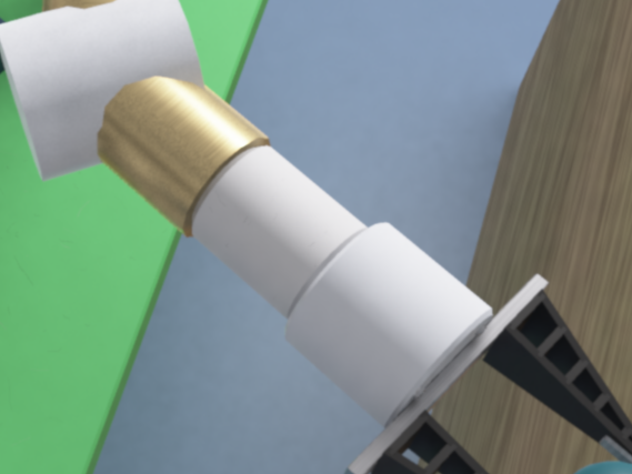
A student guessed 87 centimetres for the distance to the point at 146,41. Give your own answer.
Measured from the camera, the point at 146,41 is 45 centimetres away.
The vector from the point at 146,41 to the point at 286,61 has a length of 113.8 centimetres.
